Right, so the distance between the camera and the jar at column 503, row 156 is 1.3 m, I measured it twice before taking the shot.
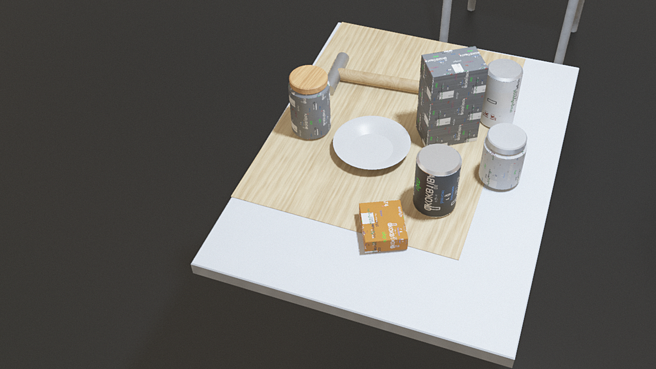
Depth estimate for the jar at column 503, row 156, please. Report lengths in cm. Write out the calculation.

Depth ≈ 130.0 cm, as given
Answer: 130.0 cm
